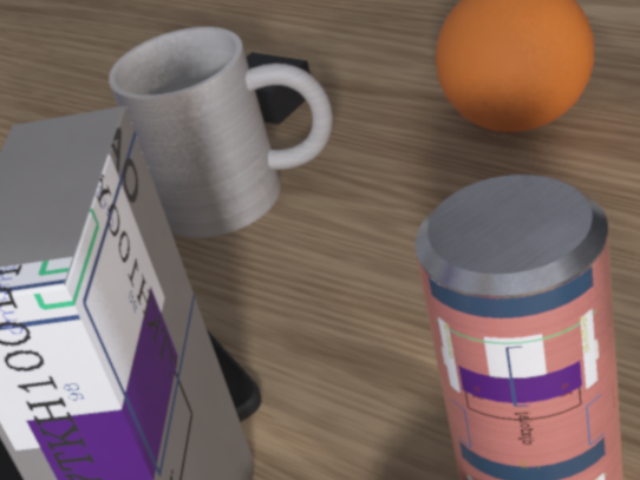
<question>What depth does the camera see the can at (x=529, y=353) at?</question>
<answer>Roughly 12.4in</answer>
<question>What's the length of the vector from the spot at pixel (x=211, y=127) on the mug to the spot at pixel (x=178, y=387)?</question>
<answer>Roughly 8.2in</answer>
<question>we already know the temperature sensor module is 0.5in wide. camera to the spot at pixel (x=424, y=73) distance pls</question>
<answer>Roughly 26.2in</answer>
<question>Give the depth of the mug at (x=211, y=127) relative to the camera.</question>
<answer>Roughly 21.5in</answer>
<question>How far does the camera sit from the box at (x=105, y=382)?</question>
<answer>Roughly 11.9in</answer>
